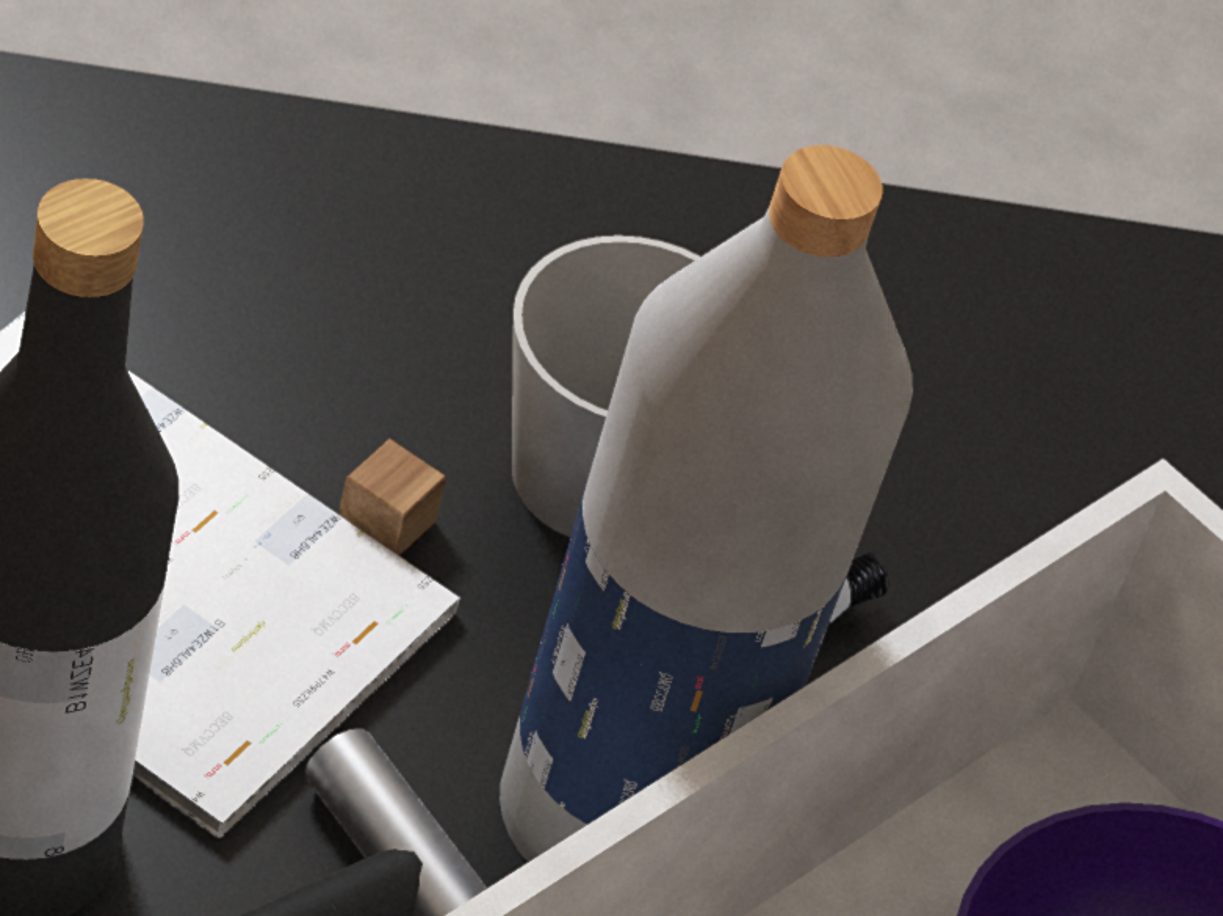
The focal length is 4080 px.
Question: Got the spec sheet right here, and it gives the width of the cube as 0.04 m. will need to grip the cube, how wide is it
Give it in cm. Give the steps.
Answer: Real size = 4.0 cm (from the question)
So the width is 4.0 cm.
